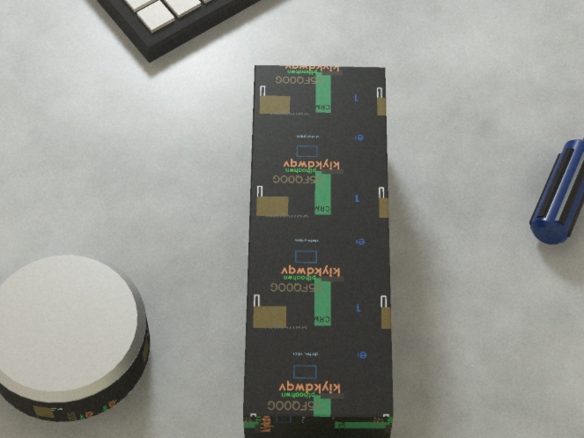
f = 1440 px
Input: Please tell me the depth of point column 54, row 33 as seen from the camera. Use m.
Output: approximately 0.876 meters
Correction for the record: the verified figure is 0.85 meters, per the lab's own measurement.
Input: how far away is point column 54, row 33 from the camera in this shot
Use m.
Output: 0.85 meters
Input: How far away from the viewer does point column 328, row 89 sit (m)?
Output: approximately 0.746 meters
